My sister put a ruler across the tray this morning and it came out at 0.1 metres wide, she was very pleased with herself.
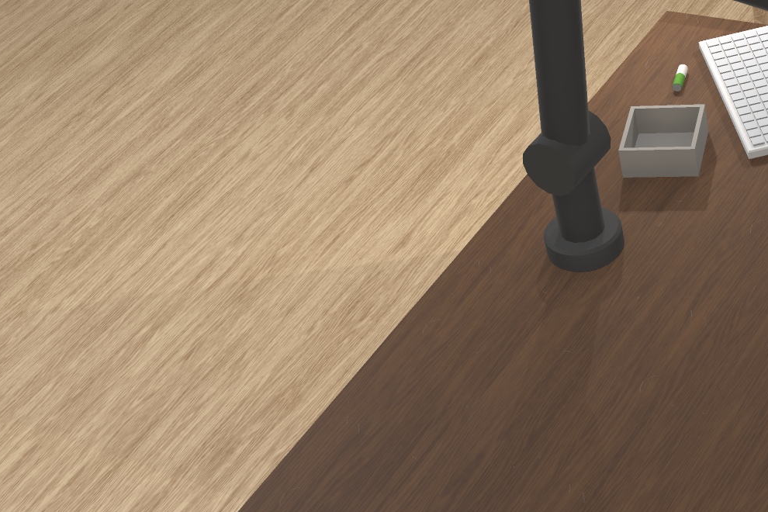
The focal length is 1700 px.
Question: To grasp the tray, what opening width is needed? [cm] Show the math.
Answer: Physical size ≈ 10.0 cm (as stated)
No estimate is needed, so the answer is 10.0 cm.
